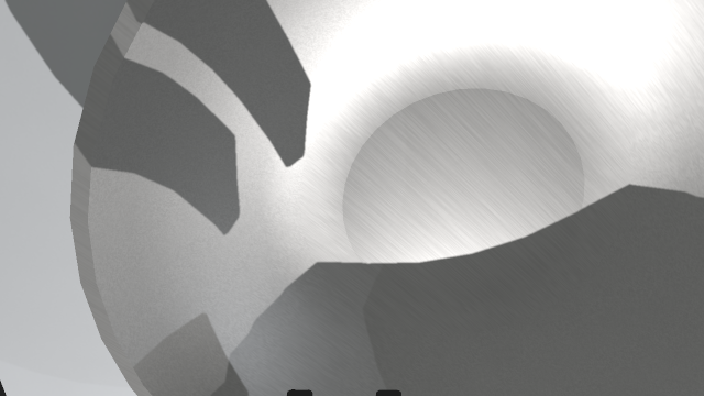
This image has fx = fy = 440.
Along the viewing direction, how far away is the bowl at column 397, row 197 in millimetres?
It's roughly 117 mm from the lens.

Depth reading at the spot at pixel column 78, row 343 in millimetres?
The camera is 148 mm from the spot at pixel column 78, row 343.

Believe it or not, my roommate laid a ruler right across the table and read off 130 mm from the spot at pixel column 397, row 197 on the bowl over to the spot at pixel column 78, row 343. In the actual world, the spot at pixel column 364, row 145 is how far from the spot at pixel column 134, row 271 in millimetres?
Straight line: 65 mm.

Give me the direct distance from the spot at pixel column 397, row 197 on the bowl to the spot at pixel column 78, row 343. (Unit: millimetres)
The answer is 130 mm.

